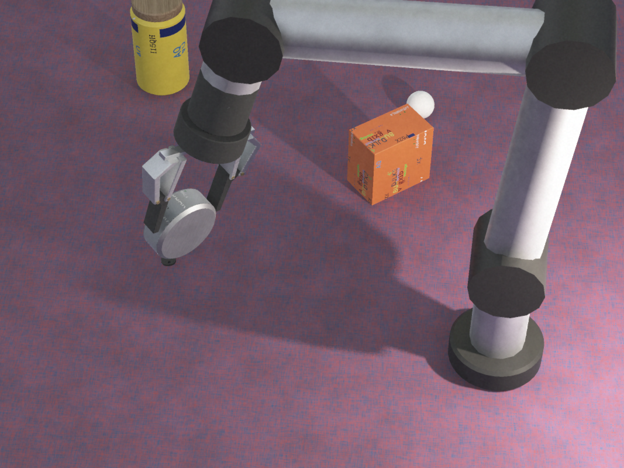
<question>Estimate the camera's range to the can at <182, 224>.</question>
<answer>171 cm.</answer>
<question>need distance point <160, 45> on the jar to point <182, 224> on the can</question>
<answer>45 cm.</answer>
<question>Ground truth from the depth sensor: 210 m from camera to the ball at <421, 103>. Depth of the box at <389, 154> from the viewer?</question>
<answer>195 cm.</answer>
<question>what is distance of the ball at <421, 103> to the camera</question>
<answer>About 210 cm, going by the photo. Is 210 m a typo?</answer>
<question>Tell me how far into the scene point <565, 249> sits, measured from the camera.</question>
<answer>195 cm.</answer>
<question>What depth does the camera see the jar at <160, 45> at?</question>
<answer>208 cm.</answer>
